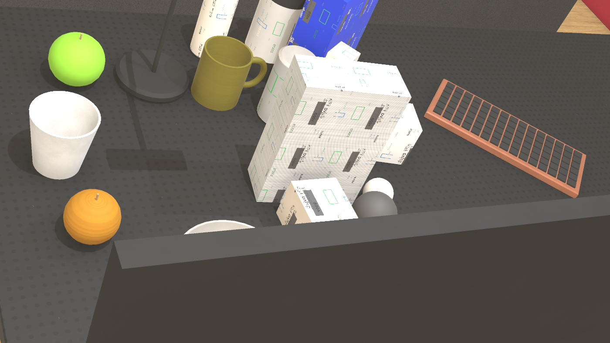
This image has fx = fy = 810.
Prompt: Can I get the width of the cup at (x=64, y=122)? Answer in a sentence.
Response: The cup at (x=64, y=122) measures 0.079 metres across.

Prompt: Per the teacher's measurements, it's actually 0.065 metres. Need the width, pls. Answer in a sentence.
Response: The width of the cup at (x=64, y=122) is 0.065 metres.

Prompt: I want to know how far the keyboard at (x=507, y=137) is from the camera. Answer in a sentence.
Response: The keyboard at (x=507, y=137) is at a depth of 1.207 metres.

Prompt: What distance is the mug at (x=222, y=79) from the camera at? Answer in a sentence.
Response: The camera sees the mug at (x=222, y=79) at a depth of 1.015 metres.

